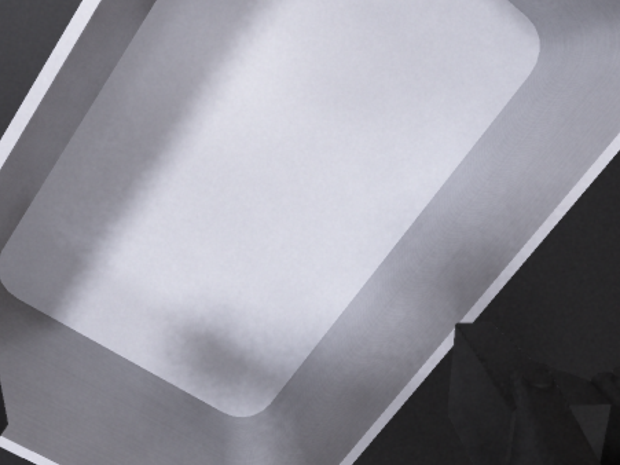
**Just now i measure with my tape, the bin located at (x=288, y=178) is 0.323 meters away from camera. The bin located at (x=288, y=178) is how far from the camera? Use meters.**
0.323 meters

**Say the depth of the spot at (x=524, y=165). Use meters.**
0.275 meters

